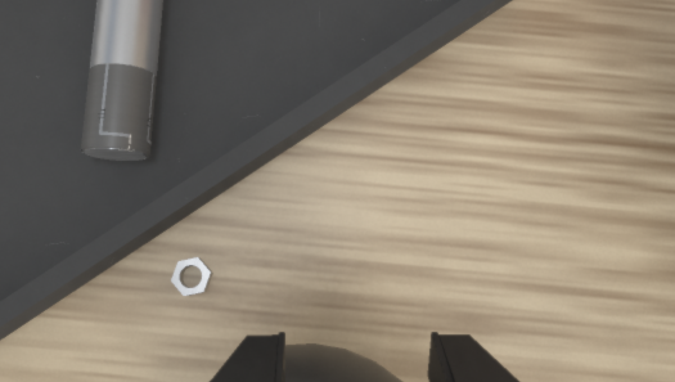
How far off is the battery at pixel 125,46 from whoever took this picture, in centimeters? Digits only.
17
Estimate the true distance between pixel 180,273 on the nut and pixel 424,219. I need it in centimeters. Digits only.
7.2
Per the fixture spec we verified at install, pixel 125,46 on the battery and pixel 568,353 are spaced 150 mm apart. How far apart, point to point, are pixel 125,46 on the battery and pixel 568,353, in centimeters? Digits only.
15
